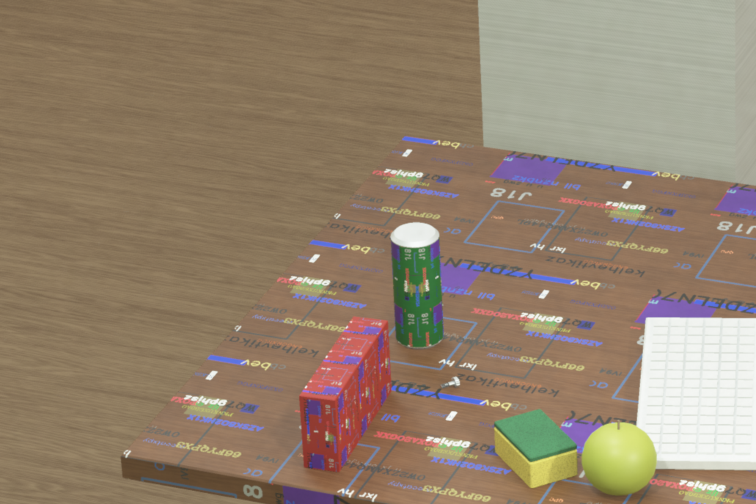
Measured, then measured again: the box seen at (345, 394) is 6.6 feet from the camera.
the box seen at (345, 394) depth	6.6 feet.
